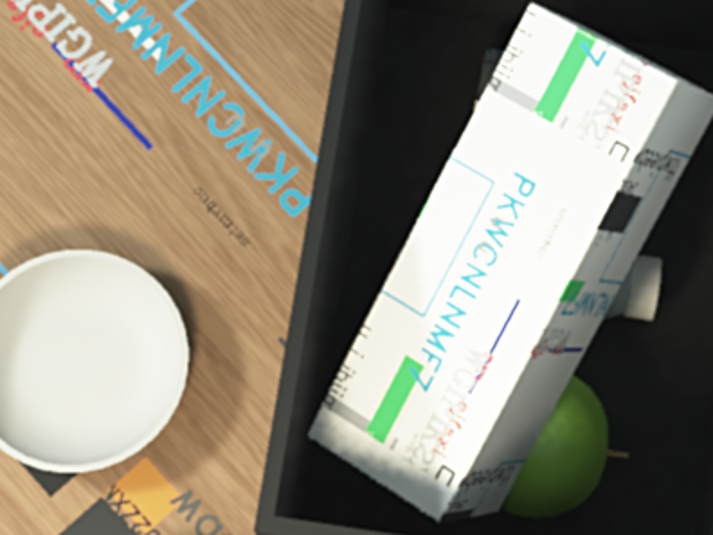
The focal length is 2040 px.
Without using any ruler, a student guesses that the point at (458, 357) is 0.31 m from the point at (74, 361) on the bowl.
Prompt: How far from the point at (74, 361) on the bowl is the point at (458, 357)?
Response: 0.232 m

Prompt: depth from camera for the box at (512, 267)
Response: 0.843 m

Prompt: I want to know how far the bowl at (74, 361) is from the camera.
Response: 0.997 m

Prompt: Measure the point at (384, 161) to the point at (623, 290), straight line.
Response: 0.142 m

